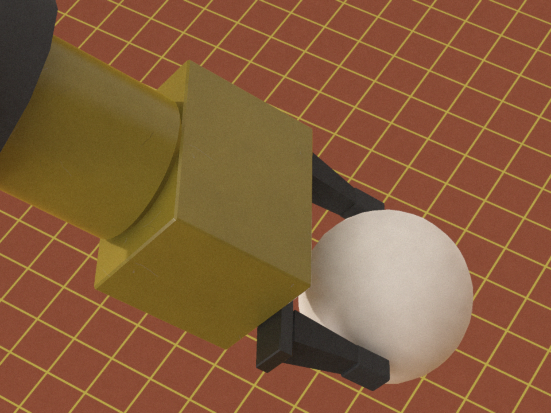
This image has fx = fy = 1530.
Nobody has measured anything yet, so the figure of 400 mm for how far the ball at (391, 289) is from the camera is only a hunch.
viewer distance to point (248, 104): 555 mm.
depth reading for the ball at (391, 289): 556 mm.
